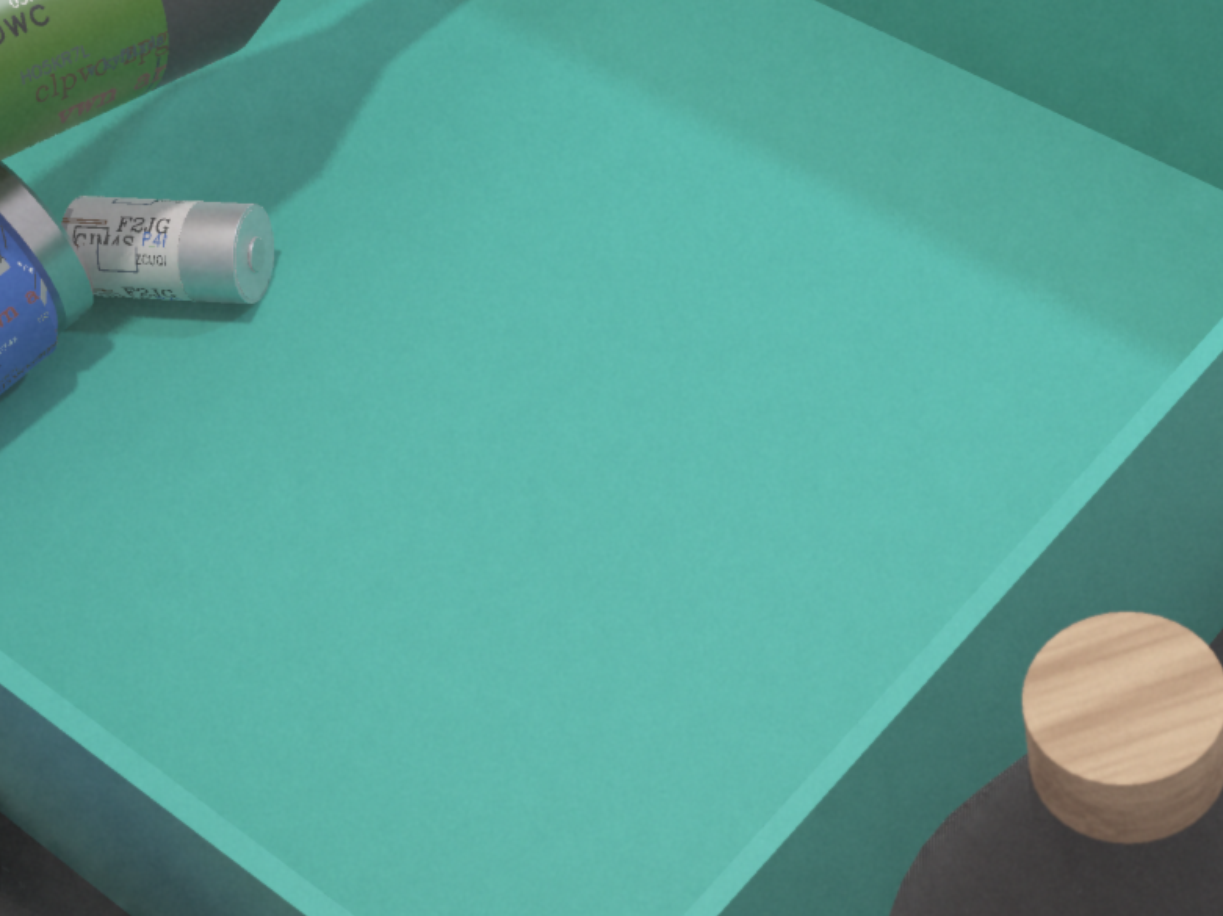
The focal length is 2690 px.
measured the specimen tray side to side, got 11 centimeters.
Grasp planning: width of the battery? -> 3.2 centimeters
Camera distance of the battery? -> 87.1 centimeters
